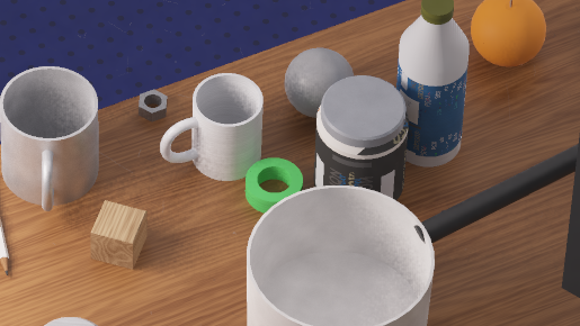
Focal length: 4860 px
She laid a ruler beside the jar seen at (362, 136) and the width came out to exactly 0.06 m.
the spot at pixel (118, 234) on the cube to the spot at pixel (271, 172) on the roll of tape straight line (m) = 0.13
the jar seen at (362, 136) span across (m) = 0.06
